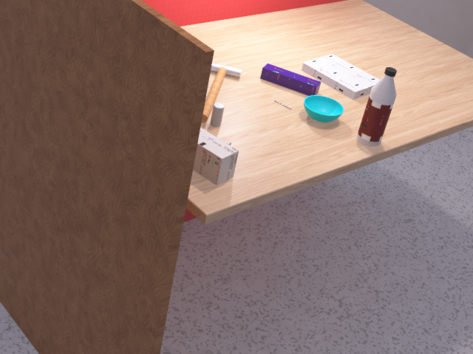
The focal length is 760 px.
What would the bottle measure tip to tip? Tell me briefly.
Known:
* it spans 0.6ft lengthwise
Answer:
0.6ft end to end.
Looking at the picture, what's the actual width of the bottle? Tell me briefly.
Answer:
0.2ft wide.
